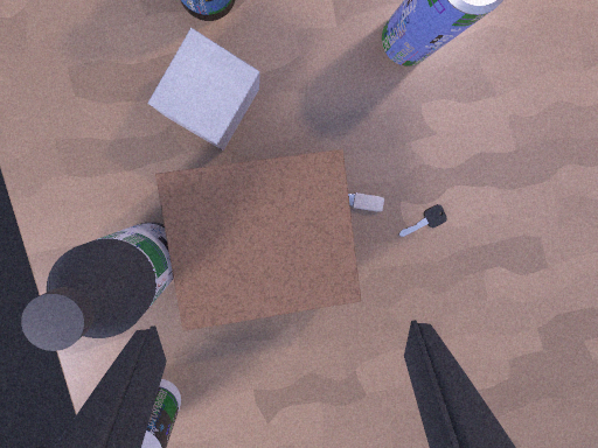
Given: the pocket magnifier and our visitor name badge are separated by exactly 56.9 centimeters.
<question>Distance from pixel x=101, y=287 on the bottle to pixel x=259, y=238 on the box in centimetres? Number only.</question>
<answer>12.8</answer>
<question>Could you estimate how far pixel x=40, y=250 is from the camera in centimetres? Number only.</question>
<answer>38.7</answer>
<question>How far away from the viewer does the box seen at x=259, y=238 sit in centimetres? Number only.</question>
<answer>32.7</answer>
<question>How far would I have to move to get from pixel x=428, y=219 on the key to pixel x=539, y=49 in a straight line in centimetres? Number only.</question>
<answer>21.2</answer>
